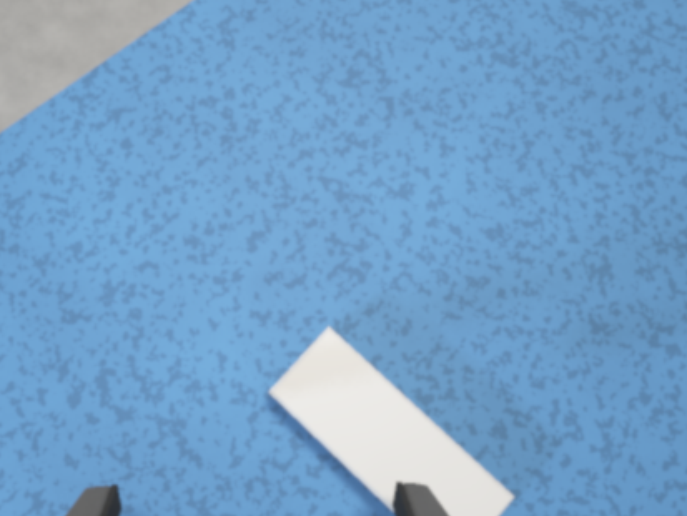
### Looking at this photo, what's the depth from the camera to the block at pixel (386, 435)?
It's 156 millimeters away.

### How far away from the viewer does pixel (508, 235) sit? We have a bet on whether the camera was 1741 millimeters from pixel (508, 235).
I'd estimate 198 millimeters.

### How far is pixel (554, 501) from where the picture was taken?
I'd estimate 175 millimeters.

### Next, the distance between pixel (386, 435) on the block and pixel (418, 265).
approx 67 millimeters

